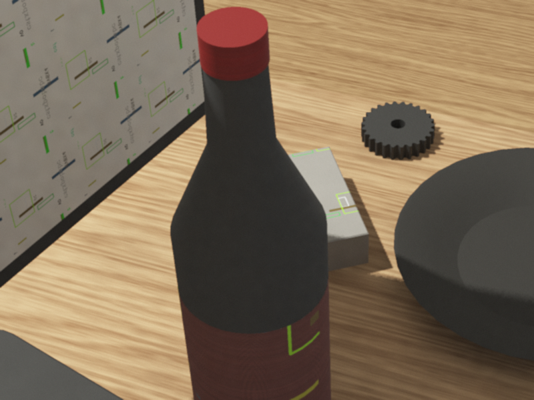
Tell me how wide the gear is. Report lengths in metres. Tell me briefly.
Looks like 0.054 m.

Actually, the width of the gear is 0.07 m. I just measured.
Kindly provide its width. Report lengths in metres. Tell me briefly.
0.07 m

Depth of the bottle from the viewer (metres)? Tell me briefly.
That's 0.703 m.

